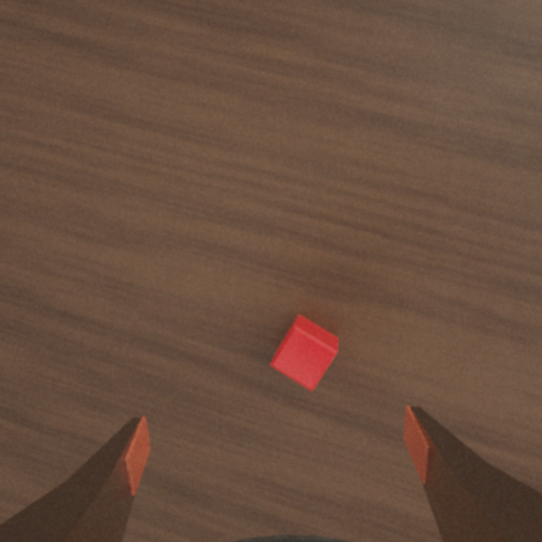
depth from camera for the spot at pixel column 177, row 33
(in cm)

About 22 cm.

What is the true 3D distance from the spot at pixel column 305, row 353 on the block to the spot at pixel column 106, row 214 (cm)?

About 12.9 cm.

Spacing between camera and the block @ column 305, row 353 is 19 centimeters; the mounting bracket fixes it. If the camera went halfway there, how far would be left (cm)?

9.5 cm.

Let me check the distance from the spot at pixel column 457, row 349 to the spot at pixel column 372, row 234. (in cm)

About 6.4 cm.

